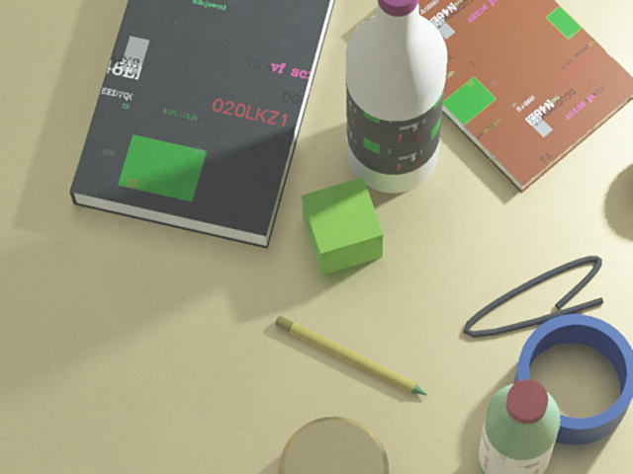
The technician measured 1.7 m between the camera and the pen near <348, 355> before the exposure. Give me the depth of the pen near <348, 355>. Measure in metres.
1.7 m.
